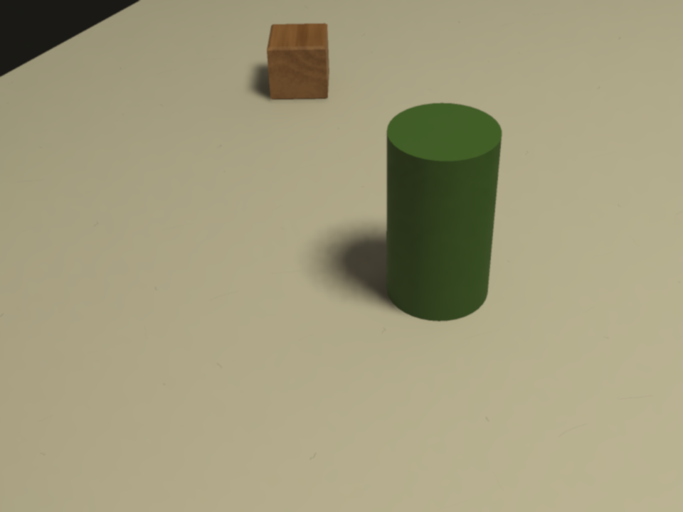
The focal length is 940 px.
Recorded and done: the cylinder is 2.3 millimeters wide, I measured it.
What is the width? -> Roughly 45 millimeters. The 2.3 millimeters figure must have the wrong number or unit.
